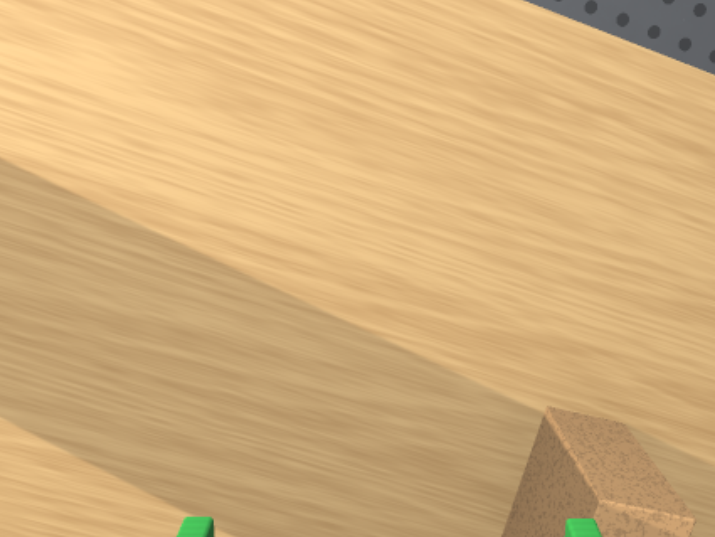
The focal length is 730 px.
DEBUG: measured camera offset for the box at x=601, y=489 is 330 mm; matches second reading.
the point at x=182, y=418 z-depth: 404 mm.
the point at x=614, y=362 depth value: 399 mm.
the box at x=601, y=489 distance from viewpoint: 330 mm.
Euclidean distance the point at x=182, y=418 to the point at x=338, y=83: 199 mm.
